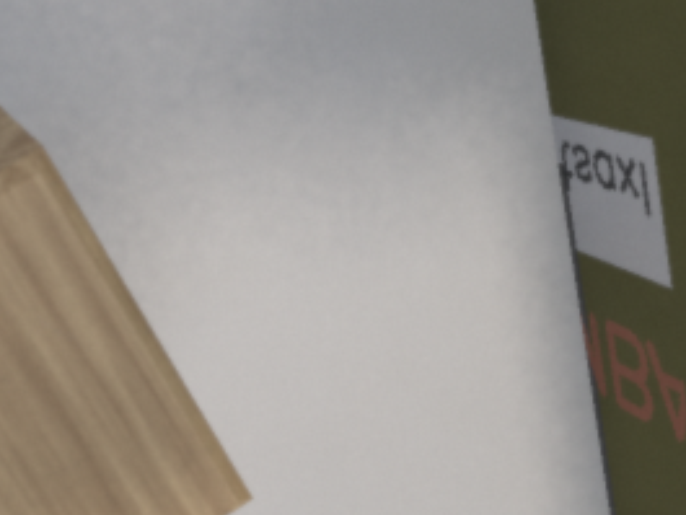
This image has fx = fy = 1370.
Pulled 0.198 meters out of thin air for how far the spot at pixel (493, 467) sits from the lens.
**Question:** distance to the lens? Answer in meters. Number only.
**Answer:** 0.18

